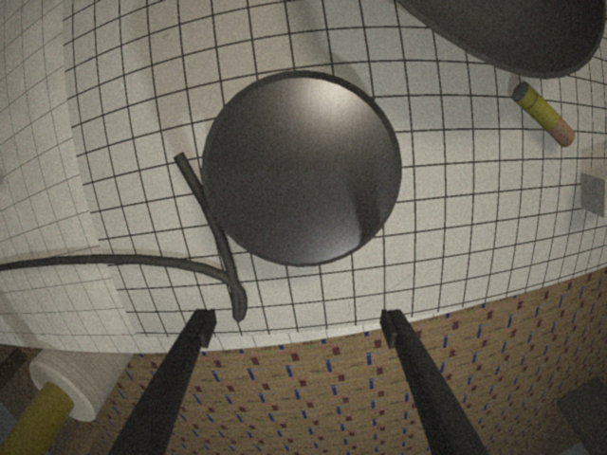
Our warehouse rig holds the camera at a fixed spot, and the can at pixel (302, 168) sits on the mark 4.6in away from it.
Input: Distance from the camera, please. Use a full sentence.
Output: The distance between the lens and the can at pixel (302, 168) is 4.6in.
